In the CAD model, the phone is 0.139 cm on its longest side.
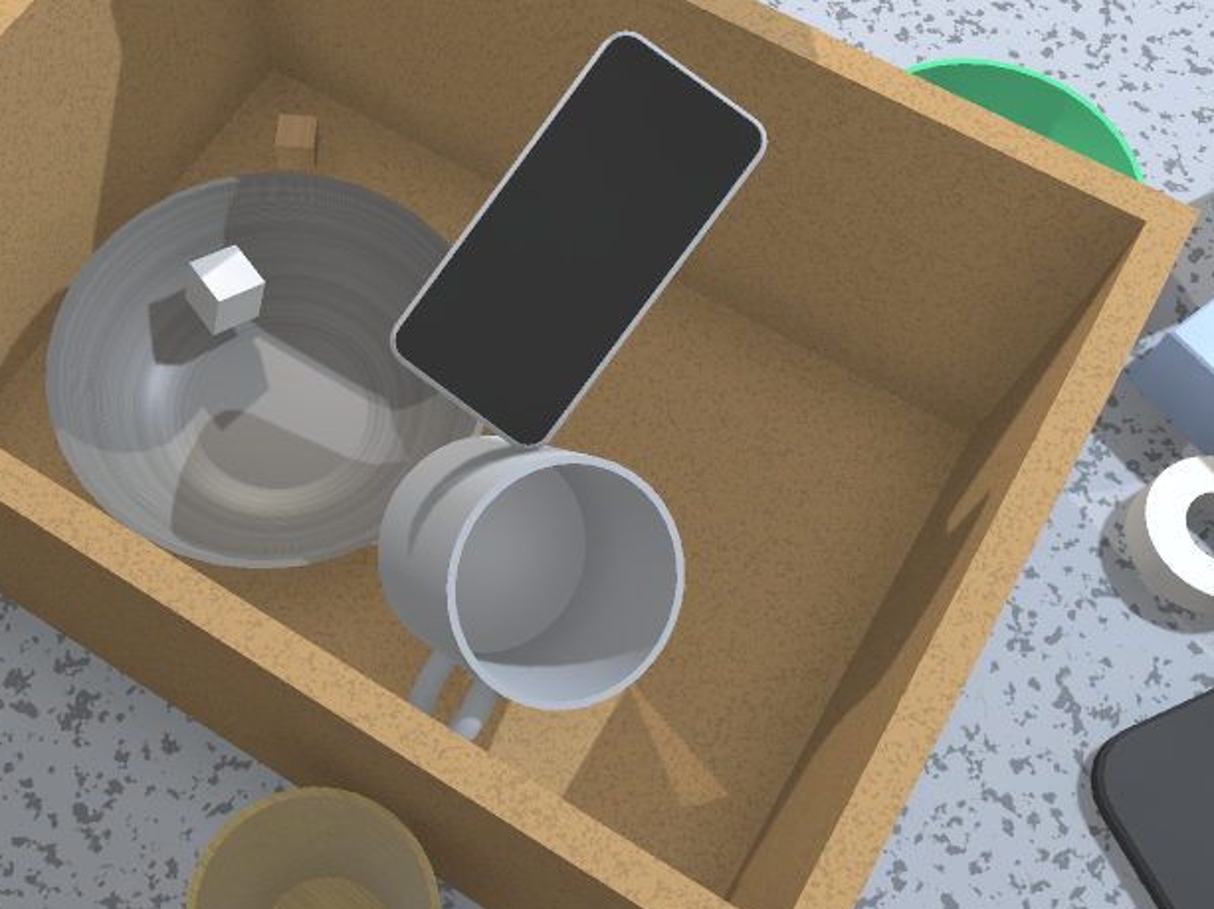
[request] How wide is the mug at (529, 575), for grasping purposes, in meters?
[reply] 0.11 m.
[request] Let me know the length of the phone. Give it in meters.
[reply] It looks closer to 0.139 m, so I'd double-check that 0.139 cm.
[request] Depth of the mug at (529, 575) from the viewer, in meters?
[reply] 0.585 m.
